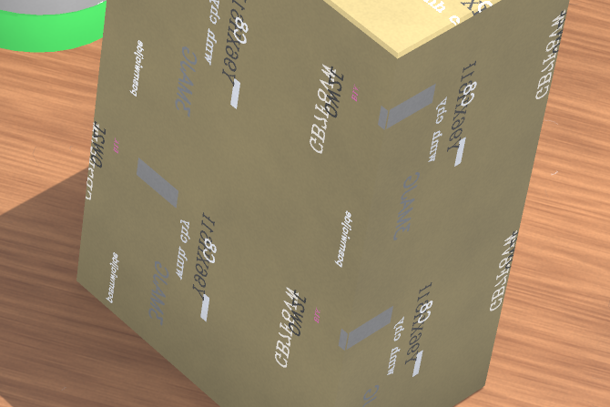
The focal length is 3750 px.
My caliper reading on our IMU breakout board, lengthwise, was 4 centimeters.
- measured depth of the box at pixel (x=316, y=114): 93 centimeters.
